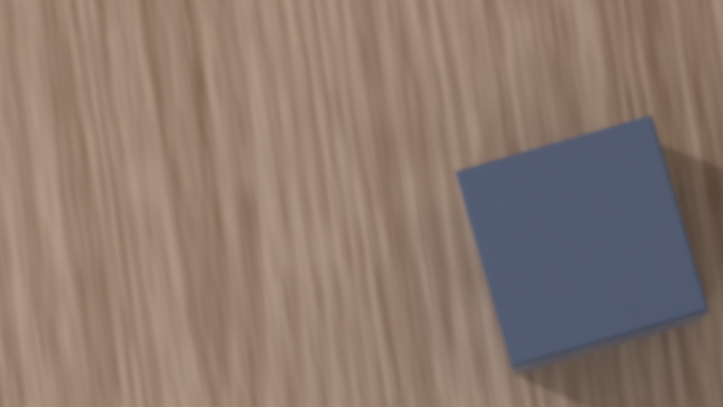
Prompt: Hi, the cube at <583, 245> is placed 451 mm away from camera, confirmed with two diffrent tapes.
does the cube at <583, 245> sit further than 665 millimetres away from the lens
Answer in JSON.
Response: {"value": false}

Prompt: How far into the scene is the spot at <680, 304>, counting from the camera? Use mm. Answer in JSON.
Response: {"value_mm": 449}

